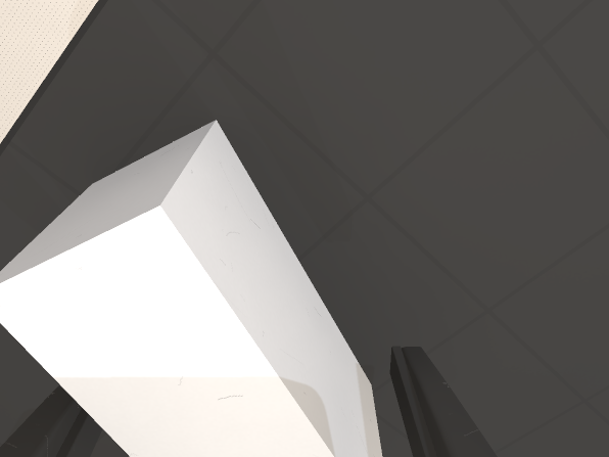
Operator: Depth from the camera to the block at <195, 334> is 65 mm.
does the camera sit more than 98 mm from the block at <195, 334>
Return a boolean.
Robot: false
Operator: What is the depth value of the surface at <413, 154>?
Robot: 93 mm
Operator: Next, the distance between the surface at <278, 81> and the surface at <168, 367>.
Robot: 52 mm
